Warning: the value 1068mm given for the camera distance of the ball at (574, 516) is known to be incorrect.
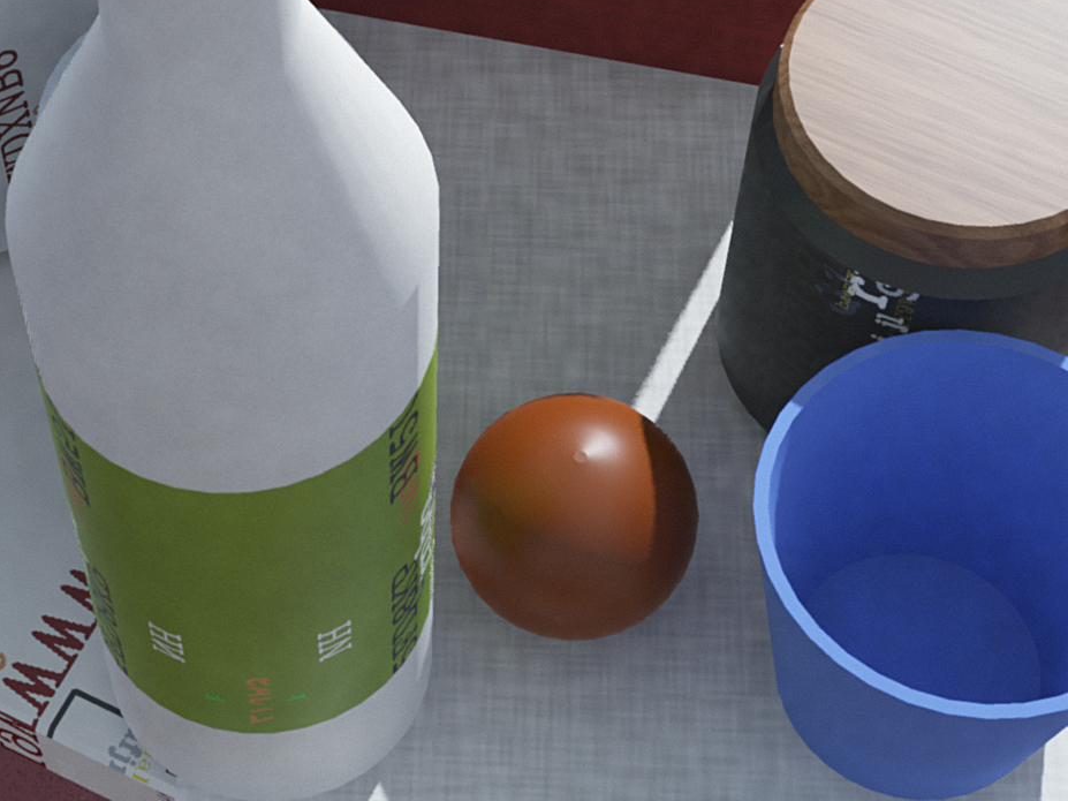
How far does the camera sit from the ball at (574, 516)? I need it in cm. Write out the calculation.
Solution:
Actual size ≈ 5.5 cm
Edges: (451, 516), (698, 516)
Size in pixels = 698 - 451 = 247 px
Focal length ≈ 2650 px
Distance from the camera = focal length * actual size / size in pixels = 2650 * 5.5 / 247 = 59.0 cm
